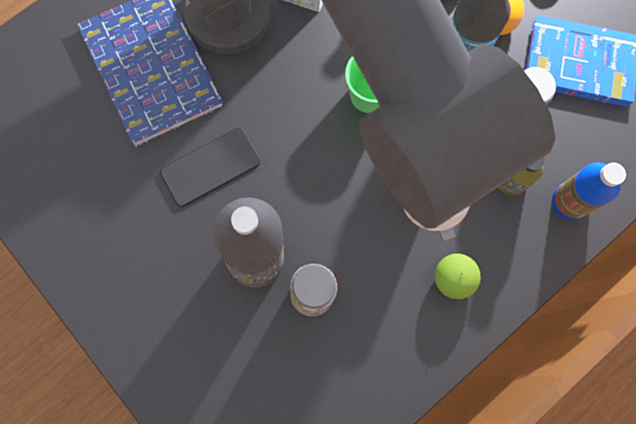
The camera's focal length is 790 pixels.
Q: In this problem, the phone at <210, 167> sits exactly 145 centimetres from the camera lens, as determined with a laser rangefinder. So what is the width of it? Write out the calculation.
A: Depth = 145.0 cm (as stated)
Endpoints: (199, 147), (221, 186)
Size in the image = √((221 − 199)² + (186 − 147)²) = 45 px
Physical size = depth × size in the image ÷ focal length = 145.0 × 45 ÷ 790 = 8.3 cm
